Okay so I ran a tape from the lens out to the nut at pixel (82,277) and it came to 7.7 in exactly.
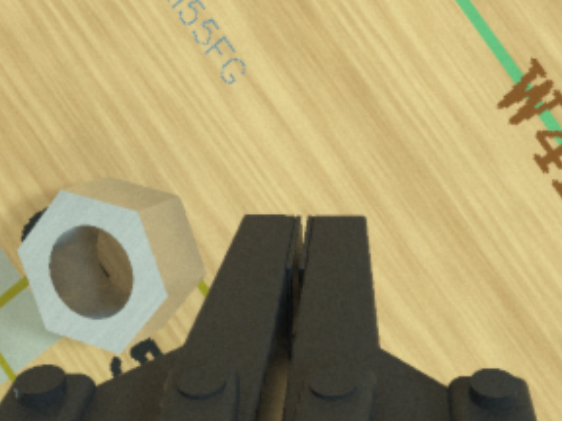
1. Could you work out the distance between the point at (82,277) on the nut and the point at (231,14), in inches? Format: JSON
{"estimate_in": 2.5}
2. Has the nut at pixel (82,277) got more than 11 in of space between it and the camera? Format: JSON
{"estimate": false}
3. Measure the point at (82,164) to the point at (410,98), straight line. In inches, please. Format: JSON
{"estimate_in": 3}
